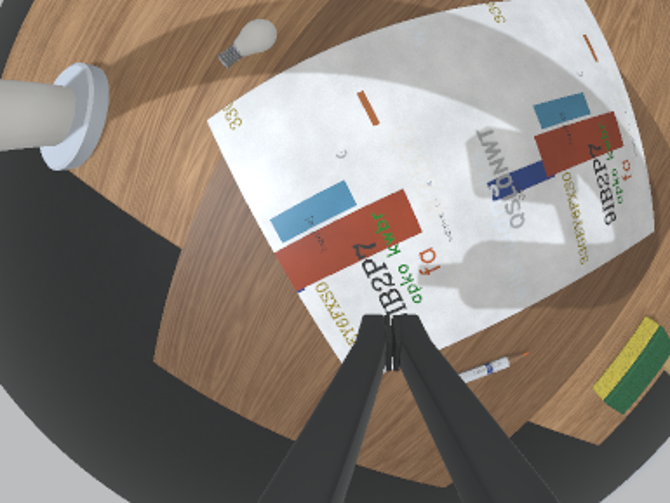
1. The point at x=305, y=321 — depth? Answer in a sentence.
That's 0.192 m.
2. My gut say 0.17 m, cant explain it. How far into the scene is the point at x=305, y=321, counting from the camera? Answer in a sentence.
It's roughly 0.192 m from the lens.
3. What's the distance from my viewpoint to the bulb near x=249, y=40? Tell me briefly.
Approximately 0.133 m.
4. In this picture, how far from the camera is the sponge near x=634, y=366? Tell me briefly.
0.151 m, roughly.
